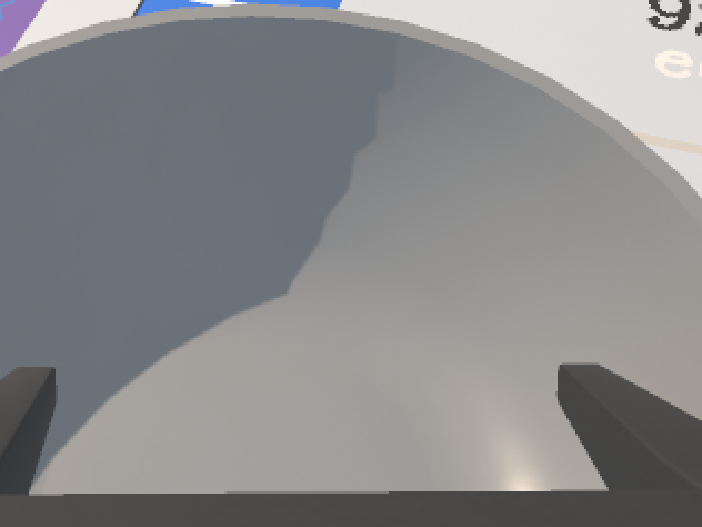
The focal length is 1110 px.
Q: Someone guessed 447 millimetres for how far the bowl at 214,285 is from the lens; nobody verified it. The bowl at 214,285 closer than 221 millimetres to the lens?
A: Yes.
